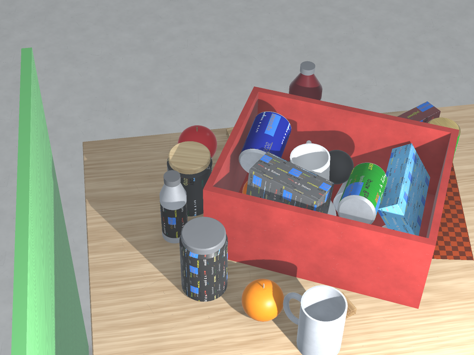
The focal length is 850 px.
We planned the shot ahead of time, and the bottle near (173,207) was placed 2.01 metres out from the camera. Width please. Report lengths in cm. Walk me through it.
Distance from the camera ≈ 201.0 cm, as given
Opposite edges: (160, 207), (186, 206)
Size in the image = sqrt((186 - 160)^2 + (207 - 206)^2) = 26 px
Physical size = distance from the camera * size in the image / focal length = 201.0 * 26 / 850 = 6.1 cm
